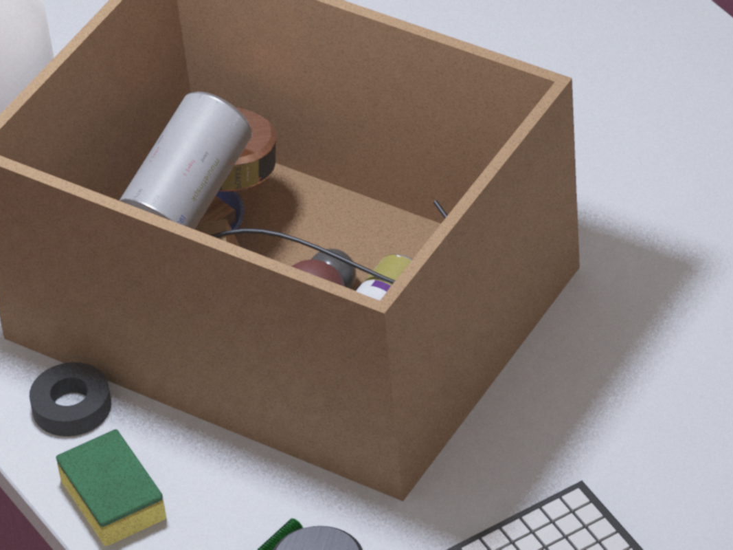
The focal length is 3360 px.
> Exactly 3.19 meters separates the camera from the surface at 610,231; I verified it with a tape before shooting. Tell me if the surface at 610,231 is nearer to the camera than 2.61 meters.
no
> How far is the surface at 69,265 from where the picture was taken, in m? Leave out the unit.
3.01
